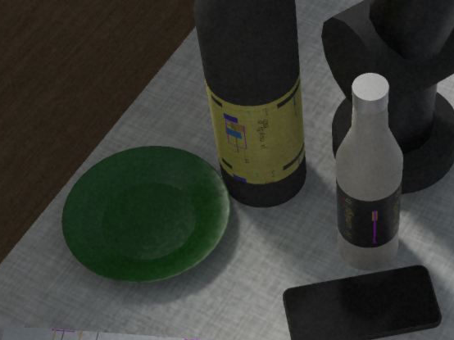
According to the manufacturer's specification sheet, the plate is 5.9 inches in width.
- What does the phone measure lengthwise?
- 5 inches
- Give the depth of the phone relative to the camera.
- 36.1 inches
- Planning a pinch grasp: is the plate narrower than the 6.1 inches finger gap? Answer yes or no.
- yes
